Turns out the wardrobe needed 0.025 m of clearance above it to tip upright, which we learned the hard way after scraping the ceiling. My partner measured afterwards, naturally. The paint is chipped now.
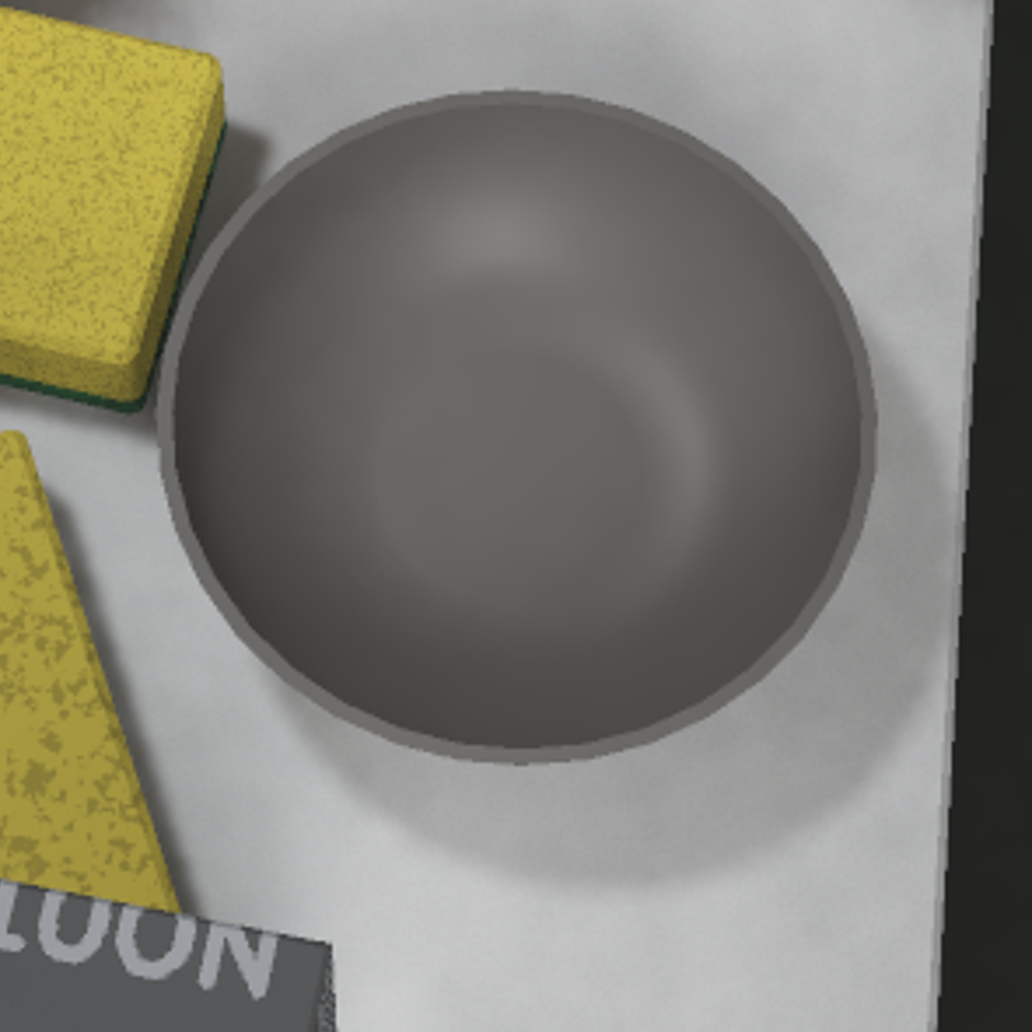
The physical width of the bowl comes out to 0.134 m.
